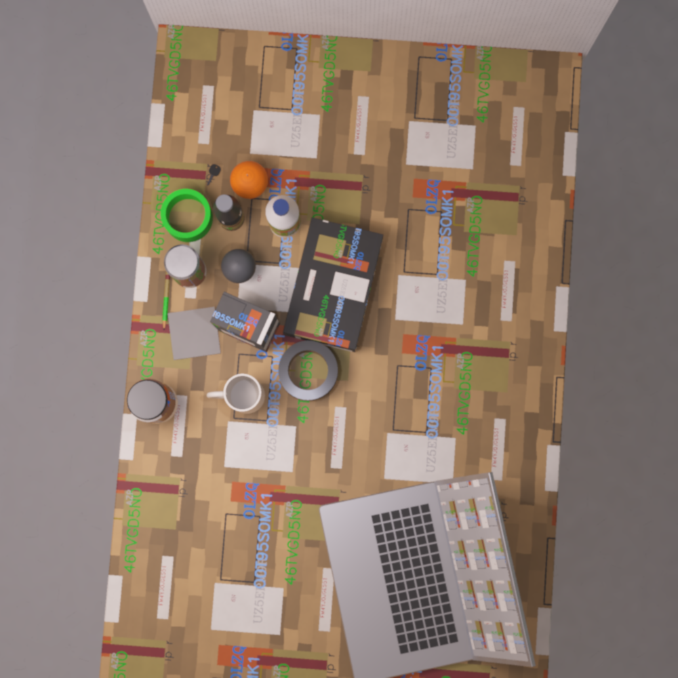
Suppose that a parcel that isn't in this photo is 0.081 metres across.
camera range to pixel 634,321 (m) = 3.29
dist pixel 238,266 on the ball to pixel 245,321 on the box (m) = 0.15
